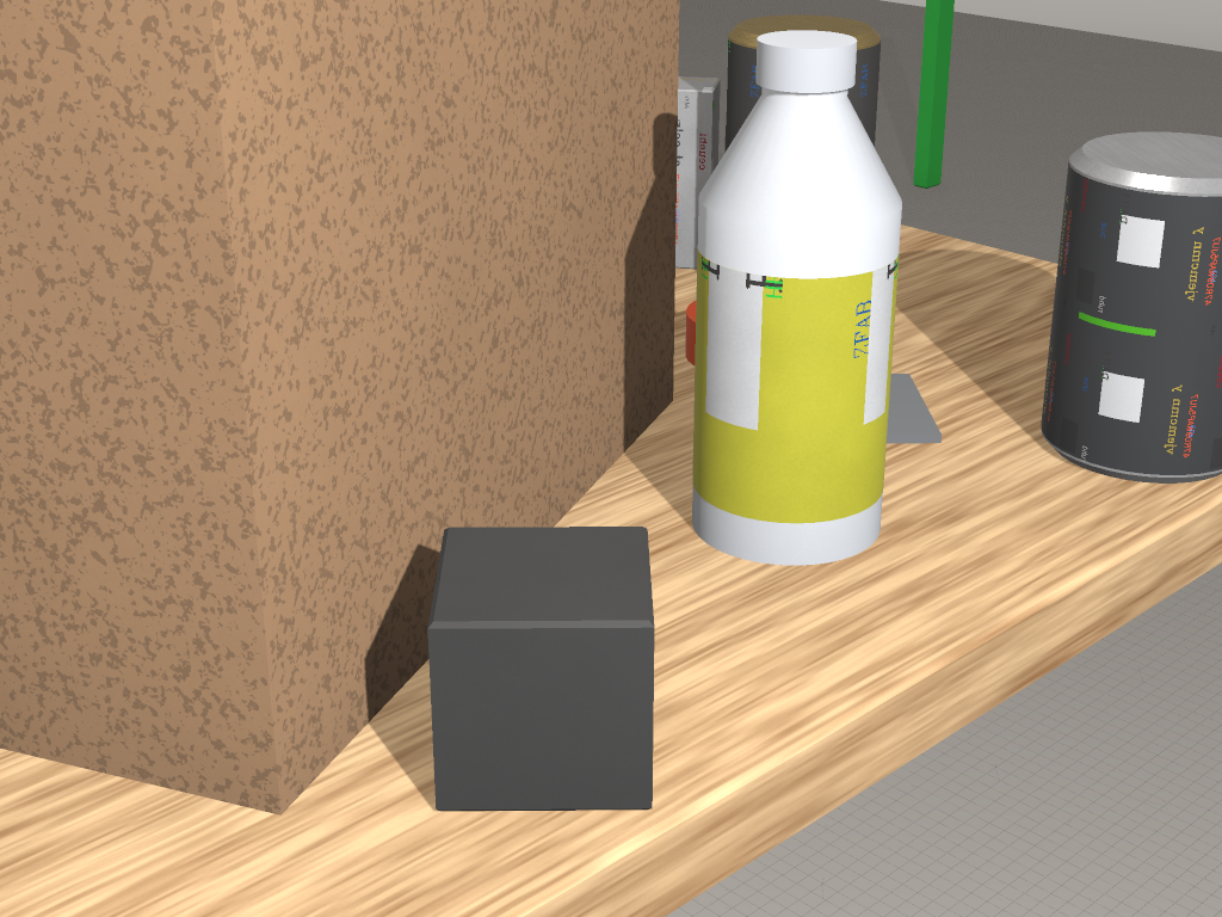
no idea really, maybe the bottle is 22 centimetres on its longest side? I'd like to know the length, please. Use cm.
Around 16.7cm.

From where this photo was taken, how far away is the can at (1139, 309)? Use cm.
Around 61cm.

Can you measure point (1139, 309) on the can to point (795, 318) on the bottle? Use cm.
Around 14cm.

